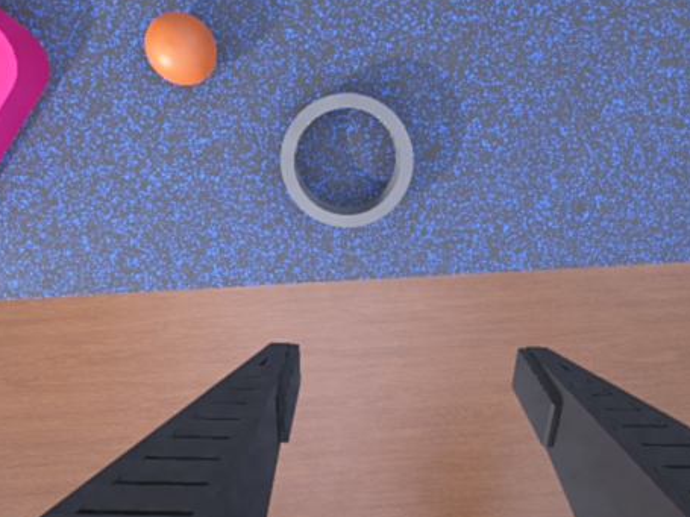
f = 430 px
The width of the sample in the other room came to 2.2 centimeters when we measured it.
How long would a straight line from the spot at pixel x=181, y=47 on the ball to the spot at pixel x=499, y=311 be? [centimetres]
102 centimeters.
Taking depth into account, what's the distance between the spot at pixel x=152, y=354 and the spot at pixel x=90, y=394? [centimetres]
22 centimeters.
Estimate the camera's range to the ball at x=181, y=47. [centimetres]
26 centimeters.
